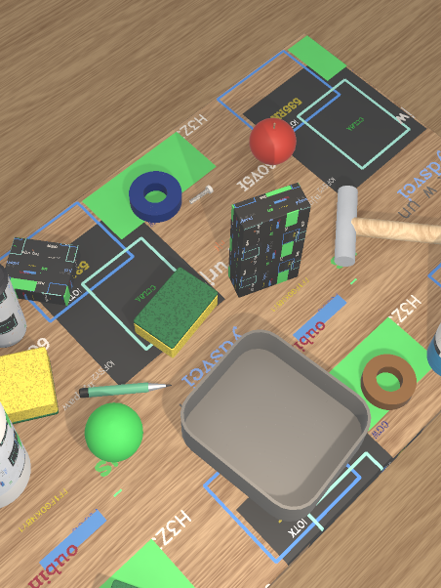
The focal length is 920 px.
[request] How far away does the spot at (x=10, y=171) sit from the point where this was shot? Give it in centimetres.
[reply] 222.3 centimetres from the camera.
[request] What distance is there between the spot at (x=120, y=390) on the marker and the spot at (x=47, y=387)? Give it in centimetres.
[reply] Estimated: 8.7 centimetres.
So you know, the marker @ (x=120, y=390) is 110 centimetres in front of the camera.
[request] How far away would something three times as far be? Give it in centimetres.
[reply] Going by the figure you gave, it's 330 centimetres.
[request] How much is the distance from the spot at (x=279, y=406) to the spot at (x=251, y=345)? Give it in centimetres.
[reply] I get 8.2 centimetres.
